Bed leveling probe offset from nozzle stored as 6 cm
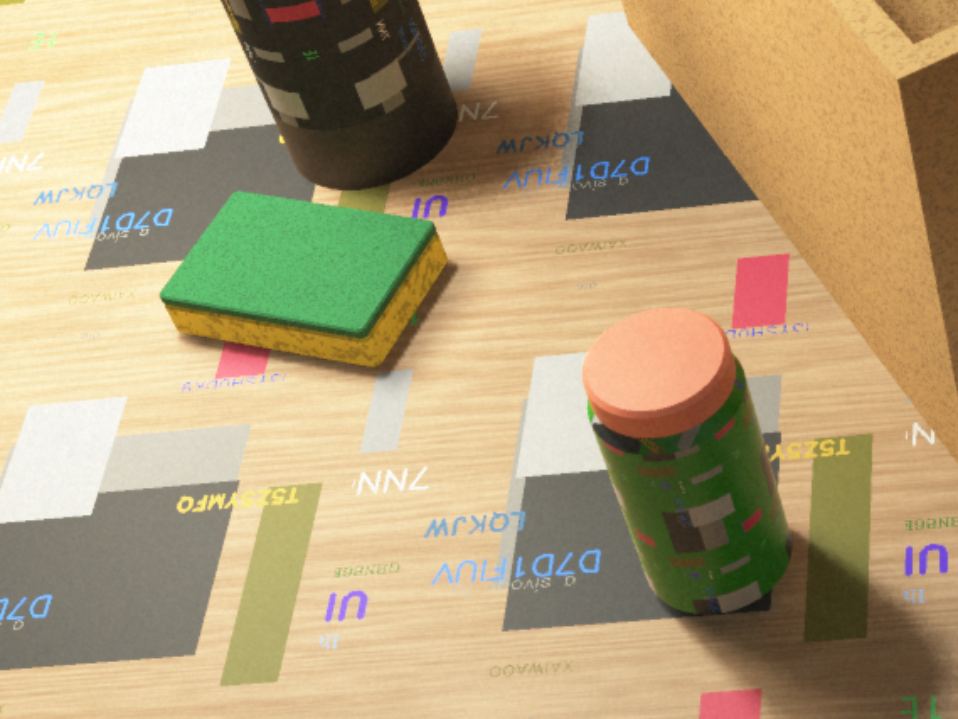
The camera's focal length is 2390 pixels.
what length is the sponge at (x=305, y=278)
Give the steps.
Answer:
Depth ≈ 112.8 cm
Endpoints: (188, 255), (423, 297)
Size in pixels = √((423 - 188)² + (297 - 255)²) = 239 px
Physical size = depth · size in pixels / focal length = 112.8 · 239 / 2390 = 11.3 cm
